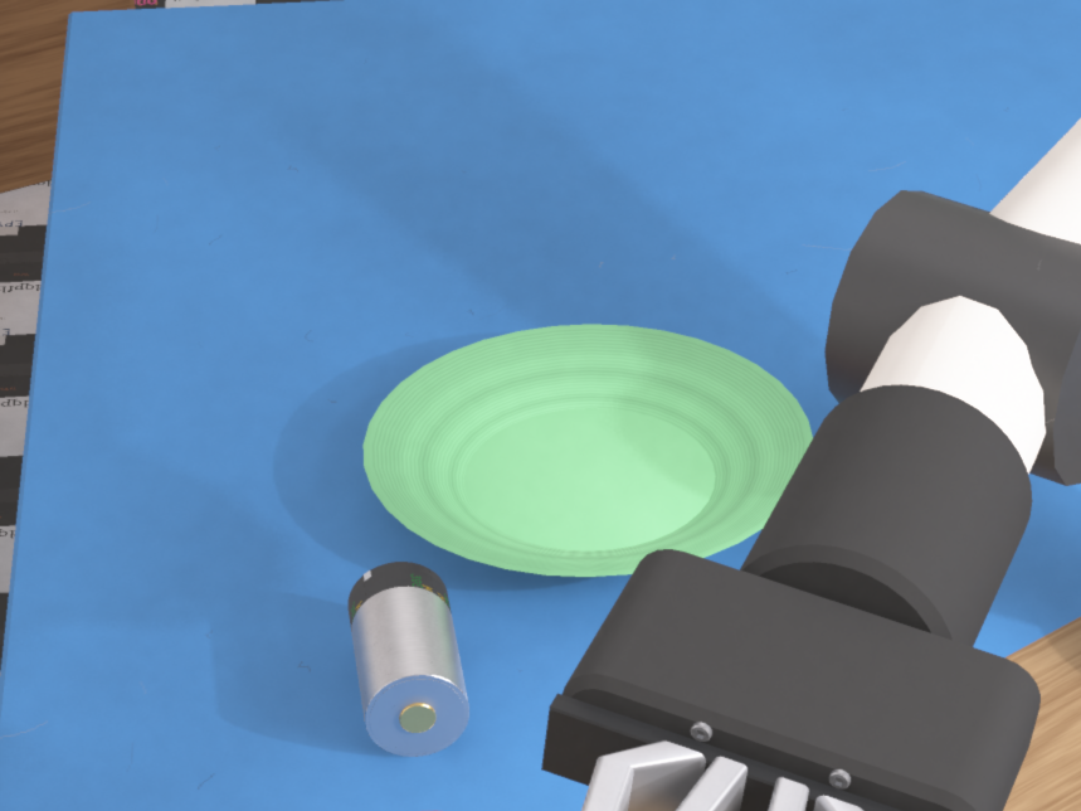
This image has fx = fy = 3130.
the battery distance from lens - 98cm
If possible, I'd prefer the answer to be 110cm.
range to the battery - 98cm
